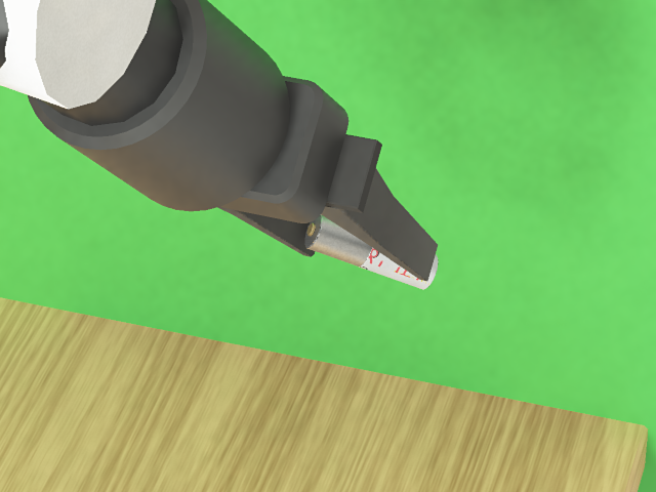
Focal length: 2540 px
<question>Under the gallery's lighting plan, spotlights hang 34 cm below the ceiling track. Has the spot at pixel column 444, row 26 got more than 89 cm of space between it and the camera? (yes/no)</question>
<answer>Yes</answer>
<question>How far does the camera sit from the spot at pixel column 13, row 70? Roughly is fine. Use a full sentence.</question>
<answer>The range from the camera to the spot at pixel column 13, row 70 is 67 cm.</answer>
